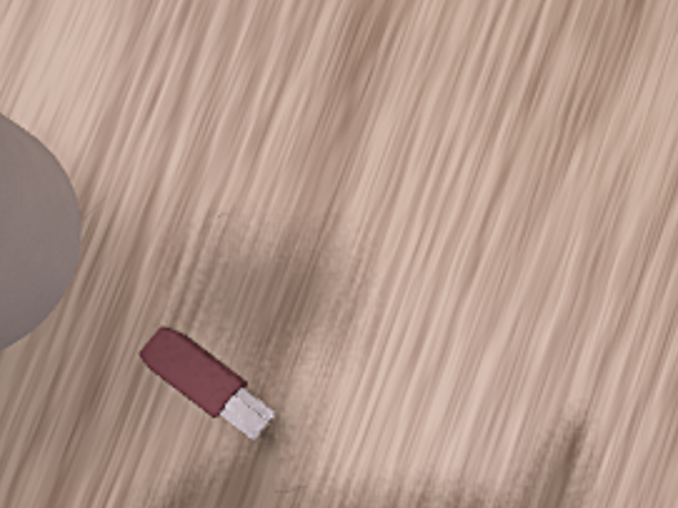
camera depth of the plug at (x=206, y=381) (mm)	300
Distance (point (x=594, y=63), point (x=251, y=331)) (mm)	165
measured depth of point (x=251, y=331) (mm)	315
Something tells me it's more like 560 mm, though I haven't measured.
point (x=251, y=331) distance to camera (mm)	315
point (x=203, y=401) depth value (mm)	299
